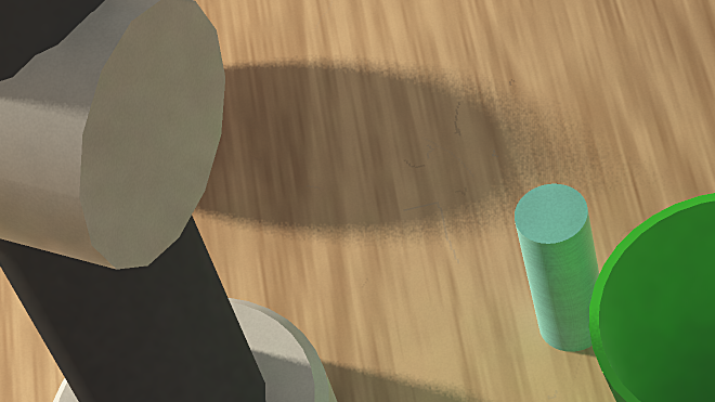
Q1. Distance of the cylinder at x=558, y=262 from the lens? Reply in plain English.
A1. The camera is separated from the cylinder at x=558, y=262 by 69.6 centimetres.

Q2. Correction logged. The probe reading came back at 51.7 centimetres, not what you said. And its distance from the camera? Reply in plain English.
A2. The range from the camera to the cylinder at x=558, y=262 is 51.7 centimetres.

